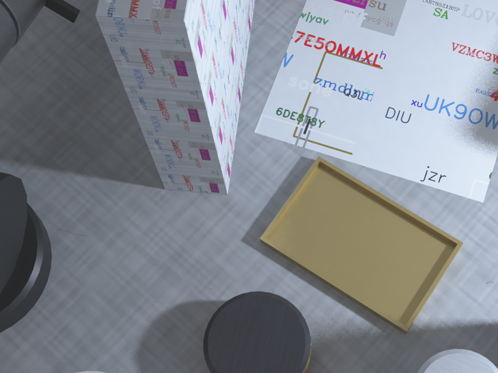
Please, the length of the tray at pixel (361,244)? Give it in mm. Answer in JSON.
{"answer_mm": 145}
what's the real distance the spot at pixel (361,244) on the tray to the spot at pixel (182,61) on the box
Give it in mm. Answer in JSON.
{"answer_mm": 273}
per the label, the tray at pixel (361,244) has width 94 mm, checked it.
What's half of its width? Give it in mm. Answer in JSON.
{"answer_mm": 47}
